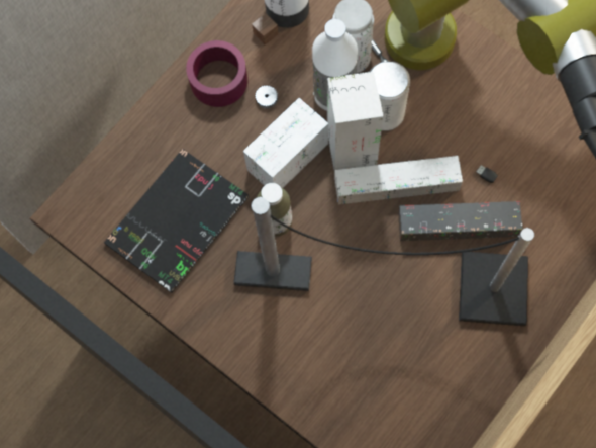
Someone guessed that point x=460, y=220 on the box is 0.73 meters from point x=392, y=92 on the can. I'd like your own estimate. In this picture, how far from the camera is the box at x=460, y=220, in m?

1.51 meters.

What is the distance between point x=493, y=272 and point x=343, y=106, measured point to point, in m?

0.36 meters.

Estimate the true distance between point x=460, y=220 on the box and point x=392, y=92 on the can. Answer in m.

0.23 meters.

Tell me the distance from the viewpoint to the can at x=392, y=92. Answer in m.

1.49 meters.

